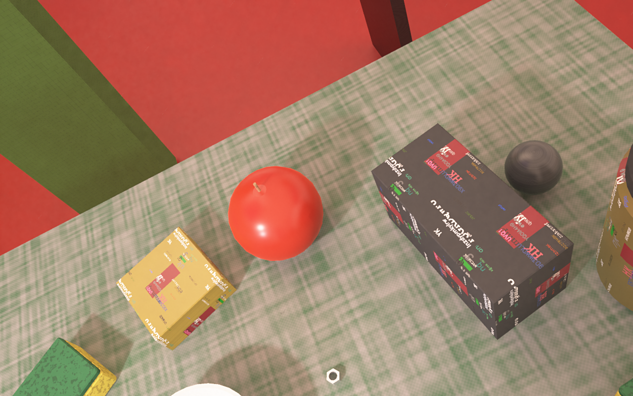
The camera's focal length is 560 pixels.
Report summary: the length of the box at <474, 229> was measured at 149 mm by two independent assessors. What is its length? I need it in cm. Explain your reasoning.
Physical span: about 14.9 cm, as given
So the length is 14.9 cm.
